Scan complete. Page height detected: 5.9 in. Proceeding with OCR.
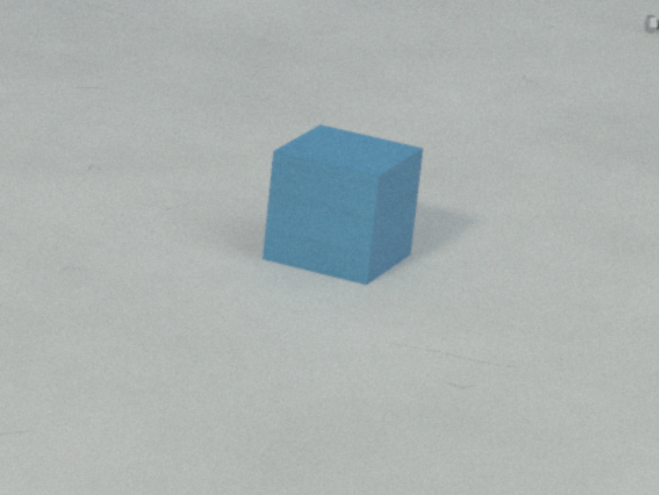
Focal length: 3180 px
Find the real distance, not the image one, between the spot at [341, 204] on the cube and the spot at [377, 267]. ~0.7 in
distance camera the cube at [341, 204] ~27.1 in
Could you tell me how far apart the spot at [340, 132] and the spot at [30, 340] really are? ~4.1 in
